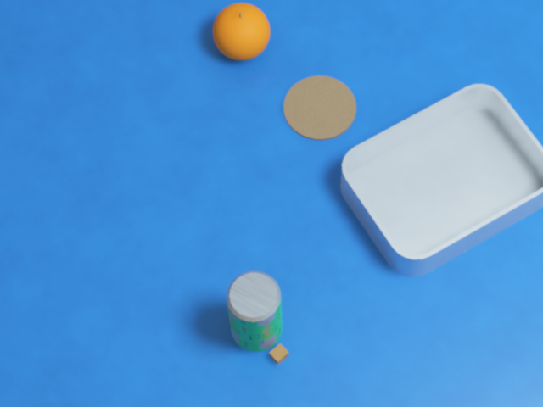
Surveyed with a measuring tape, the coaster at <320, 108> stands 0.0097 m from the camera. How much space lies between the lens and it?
I think there's been a mix-up: it looks like 1.79 m, not 0.0097 m.
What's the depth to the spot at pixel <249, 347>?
1.63 m
